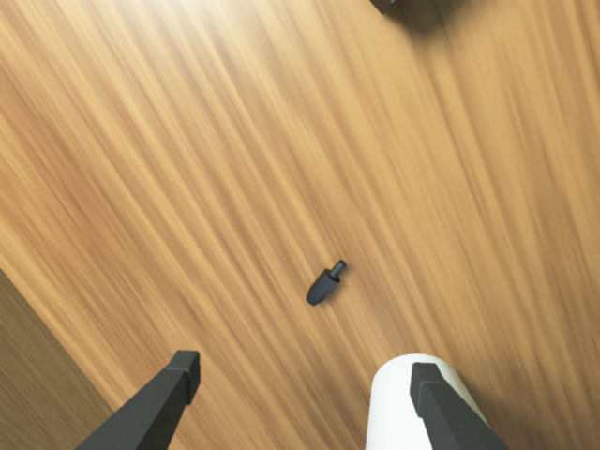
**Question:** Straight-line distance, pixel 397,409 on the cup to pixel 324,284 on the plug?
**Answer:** 7.6 centimeters.

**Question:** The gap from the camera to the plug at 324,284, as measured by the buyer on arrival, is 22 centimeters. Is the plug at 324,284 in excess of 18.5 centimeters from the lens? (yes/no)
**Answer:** Yes.

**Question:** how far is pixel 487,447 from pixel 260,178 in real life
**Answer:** 15.1 centimeters.

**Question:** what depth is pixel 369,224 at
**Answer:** 21.7 centimeters.

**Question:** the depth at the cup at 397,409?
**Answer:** 20.3 centimeters.

